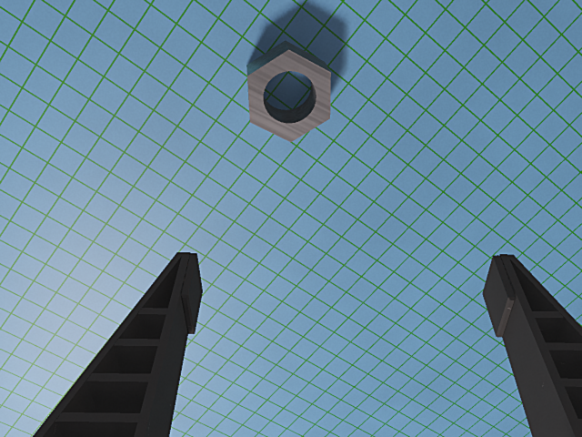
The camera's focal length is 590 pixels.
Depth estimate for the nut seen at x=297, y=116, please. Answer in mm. 240 mm
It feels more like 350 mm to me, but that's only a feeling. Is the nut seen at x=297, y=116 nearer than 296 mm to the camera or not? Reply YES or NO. YES
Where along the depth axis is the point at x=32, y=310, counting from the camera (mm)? 287 mm
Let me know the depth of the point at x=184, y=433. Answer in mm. 335 mm
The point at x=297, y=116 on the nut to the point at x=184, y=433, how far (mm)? 200 mm
